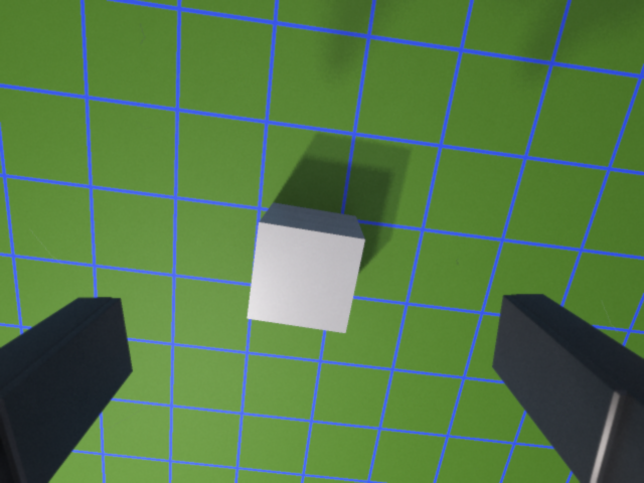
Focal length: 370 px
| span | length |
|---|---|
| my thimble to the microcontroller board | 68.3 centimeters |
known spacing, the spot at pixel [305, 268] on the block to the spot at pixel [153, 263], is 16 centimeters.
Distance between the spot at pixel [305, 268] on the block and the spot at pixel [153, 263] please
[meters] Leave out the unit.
0.16
